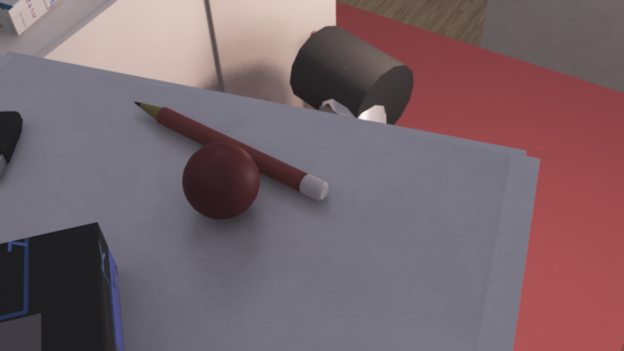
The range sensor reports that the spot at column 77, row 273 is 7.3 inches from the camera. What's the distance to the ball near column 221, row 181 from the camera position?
8.2 inches.
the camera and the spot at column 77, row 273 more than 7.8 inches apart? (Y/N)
N.
